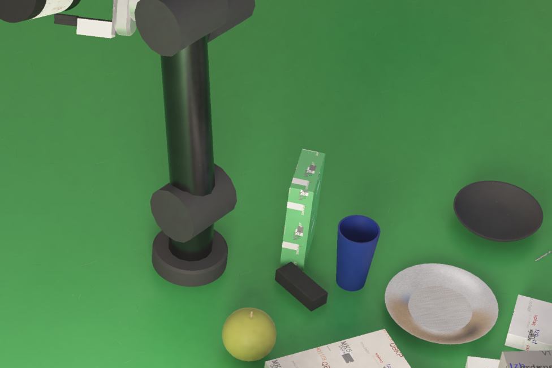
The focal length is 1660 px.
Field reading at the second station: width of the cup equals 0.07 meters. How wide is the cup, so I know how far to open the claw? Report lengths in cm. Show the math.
Actual size ≈ 7.0 cm (given)
There's nothing to calculate: the width is 7.0 cm.
